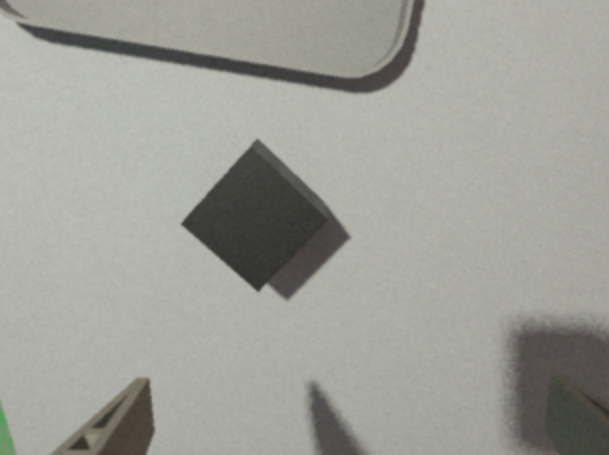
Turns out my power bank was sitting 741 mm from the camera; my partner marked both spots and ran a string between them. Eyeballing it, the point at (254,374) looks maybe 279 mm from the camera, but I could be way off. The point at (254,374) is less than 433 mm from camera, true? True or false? True
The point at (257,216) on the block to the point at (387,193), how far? 76 mm
